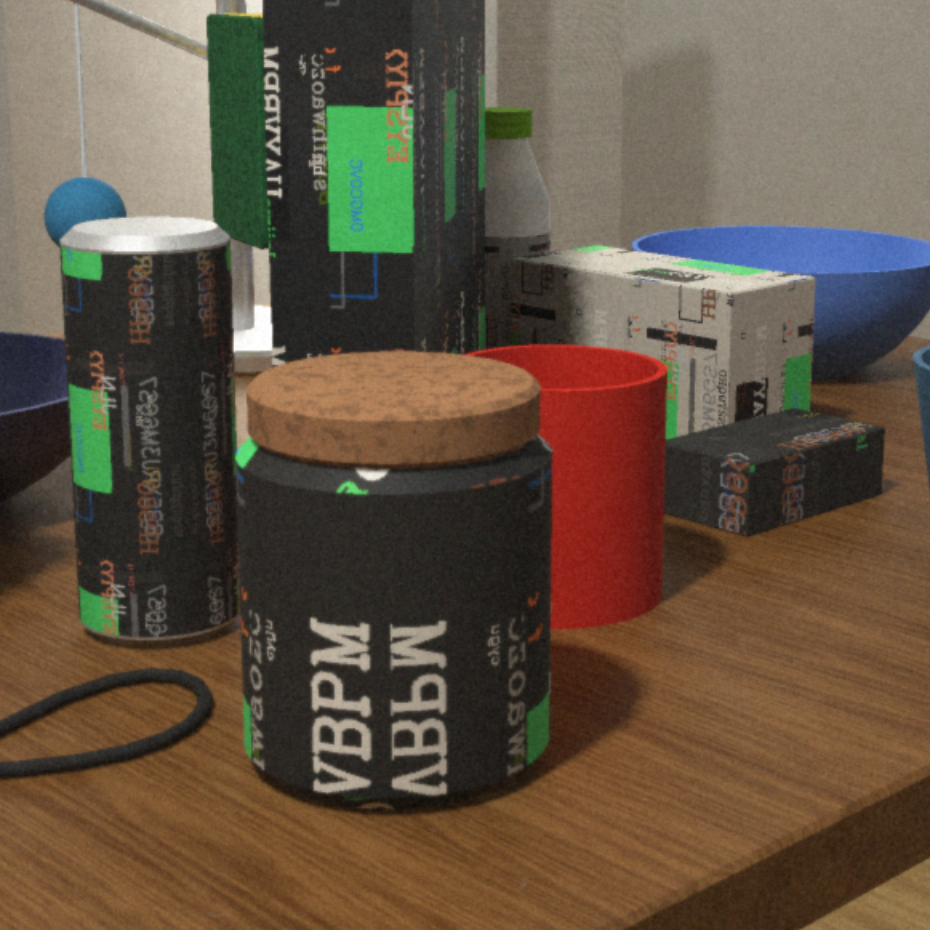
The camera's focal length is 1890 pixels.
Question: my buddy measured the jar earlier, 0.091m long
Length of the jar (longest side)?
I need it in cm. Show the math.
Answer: Real span ≈ 9.1 cm (your figure)
Answer: 9.1 cm
